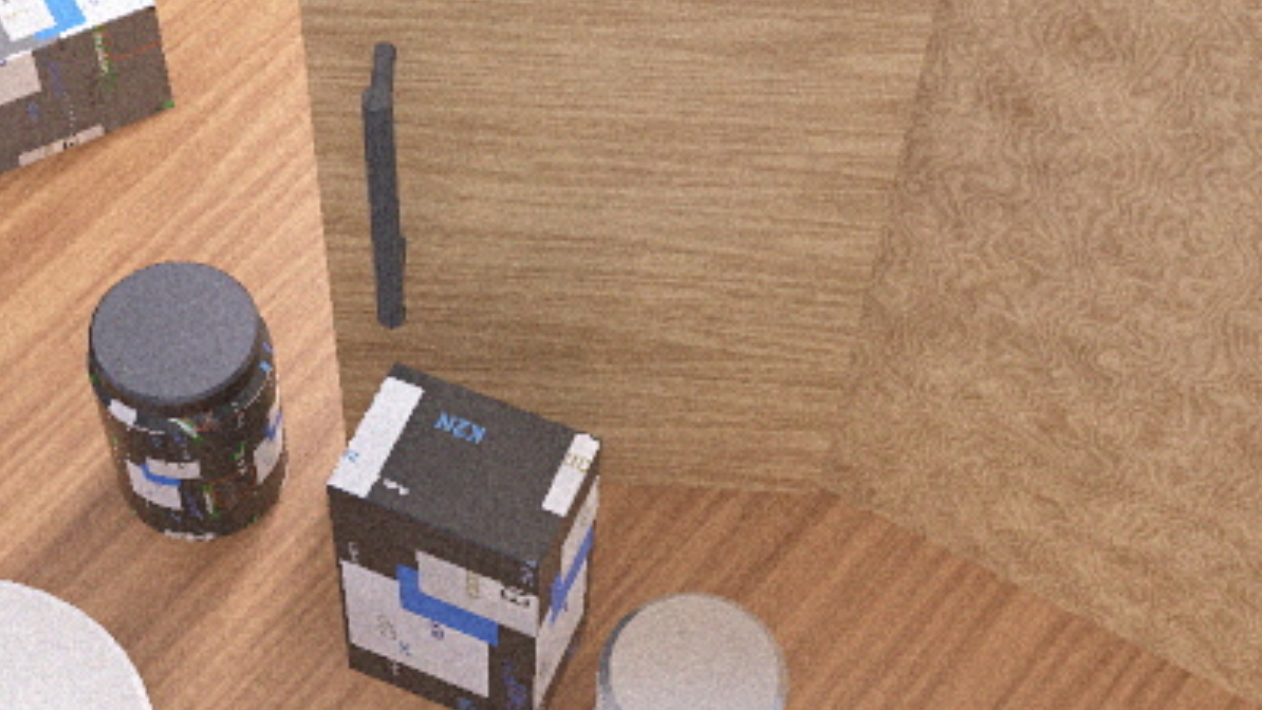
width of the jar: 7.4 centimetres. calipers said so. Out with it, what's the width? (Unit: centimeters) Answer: 7.4 centimetres
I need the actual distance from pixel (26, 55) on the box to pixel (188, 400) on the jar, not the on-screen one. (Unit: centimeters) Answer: 24.3 centimetres
